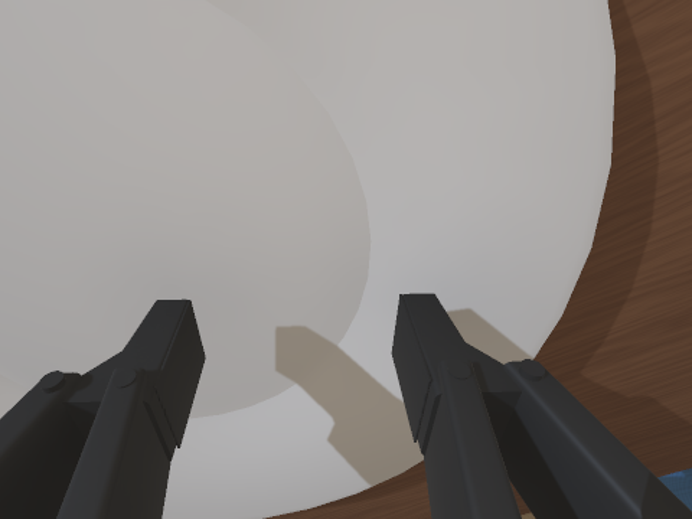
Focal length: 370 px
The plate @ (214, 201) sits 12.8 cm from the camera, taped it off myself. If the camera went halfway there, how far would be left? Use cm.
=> 6.4 cm
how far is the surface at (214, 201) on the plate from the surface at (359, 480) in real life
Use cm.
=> 16.1 cm
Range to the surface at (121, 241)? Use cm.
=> 13.2 cm
